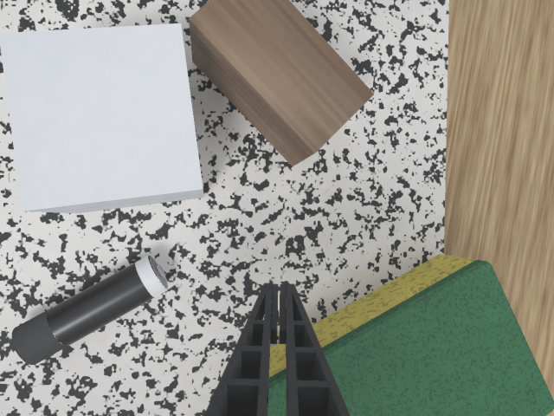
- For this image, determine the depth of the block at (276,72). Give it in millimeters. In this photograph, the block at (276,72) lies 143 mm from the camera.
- 143 mm
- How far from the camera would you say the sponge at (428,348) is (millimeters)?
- 155 mm
